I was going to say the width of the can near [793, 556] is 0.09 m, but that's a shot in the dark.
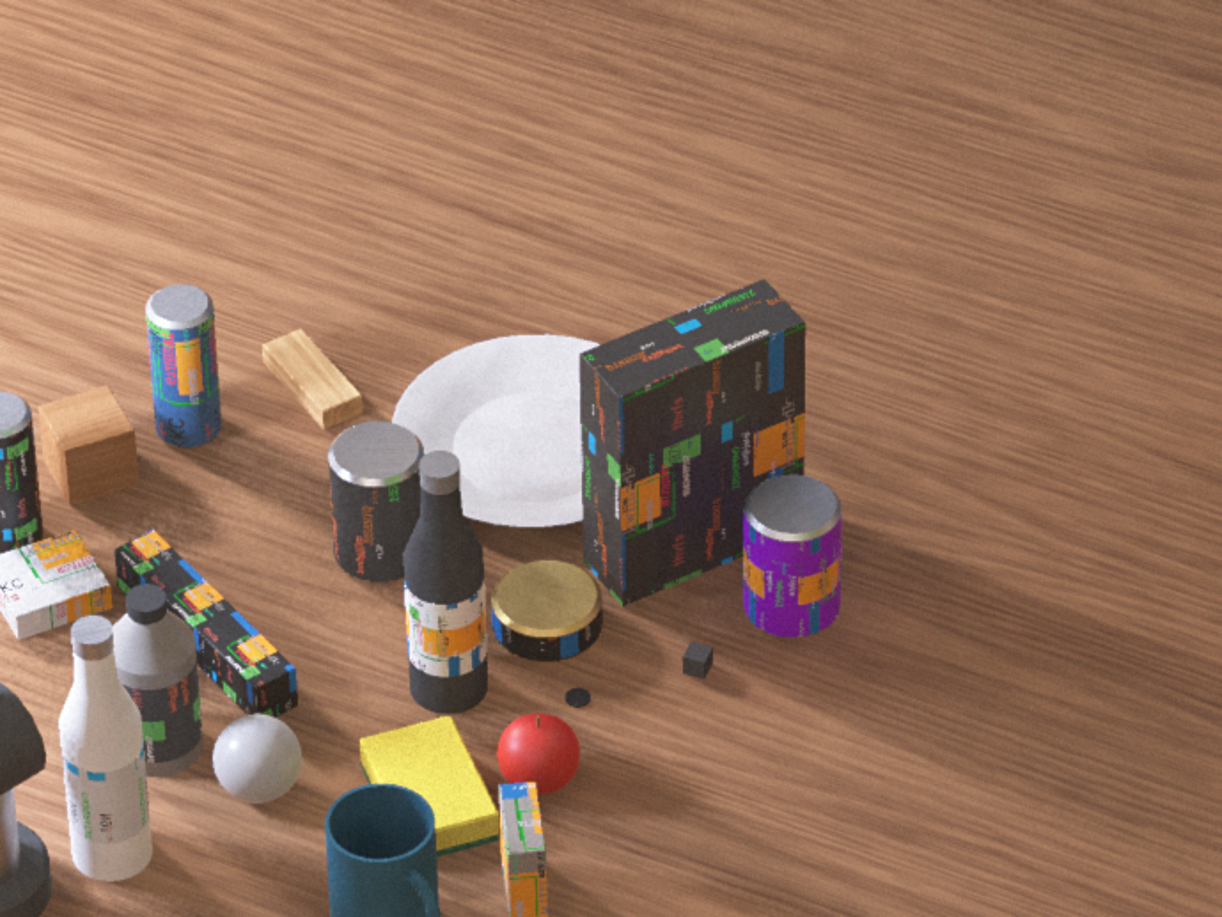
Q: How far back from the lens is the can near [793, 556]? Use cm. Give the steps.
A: True size ≈ 7.1 cm
Opposite edges: (745, 556), (839, 556)
Size in the image = 839 - 745 = 94 px
Focal length ≈ 6640 px
Distance from the camera = focal length * true size / size in the image = 6640 * 7.1 / 94 = 501.5 cm
